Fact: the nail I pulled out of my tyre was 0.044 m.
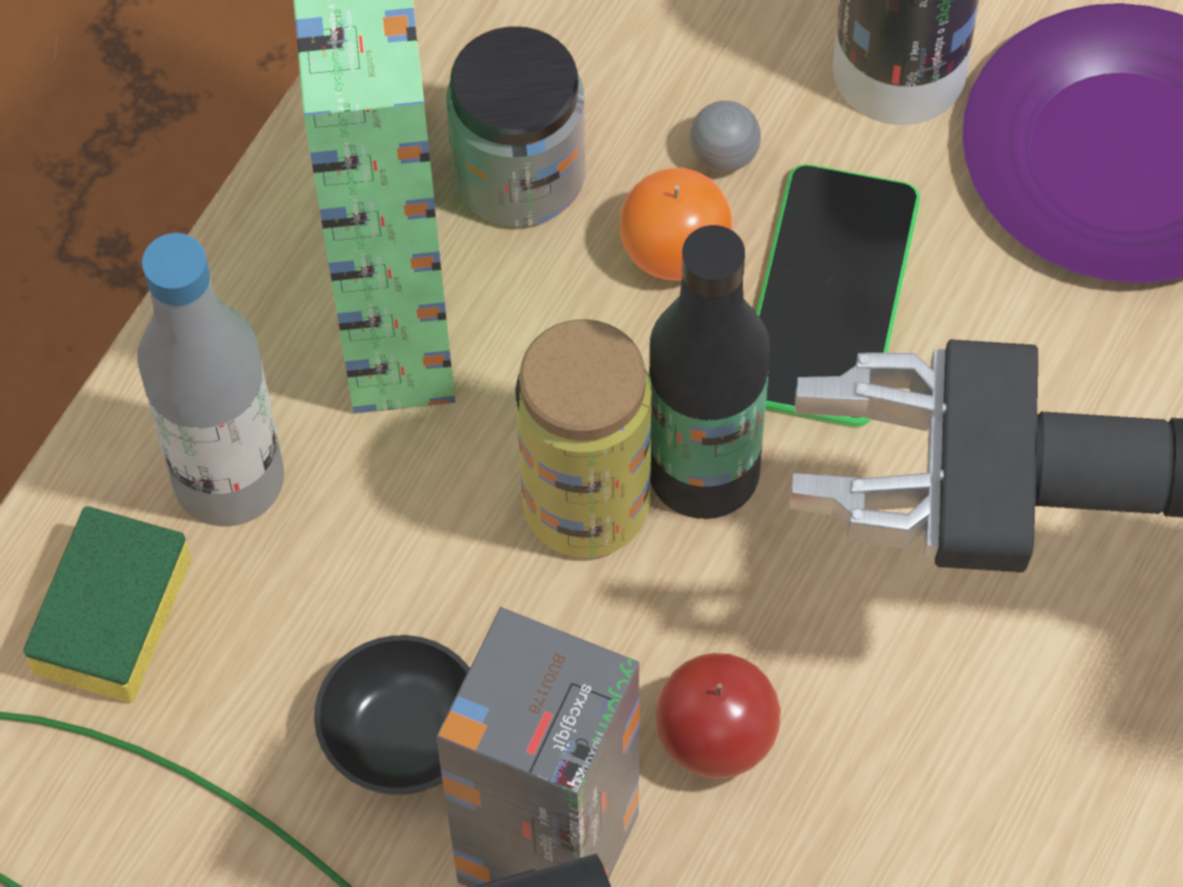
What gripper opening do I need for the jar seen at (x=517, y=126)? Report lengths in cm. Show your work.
Distance from the camera ≈ 176.1 cm
Opposite edges: (449, 130), (584, 121)
Size in pixels = sqrt((584 - 449)^2 + (130 - 121)^2) = 135 px
Focal length ≈ 3290 px
Real size = distance from the camera * size in pixels / focal length = 176.1 * 135 / 3290 = 7.2 cm
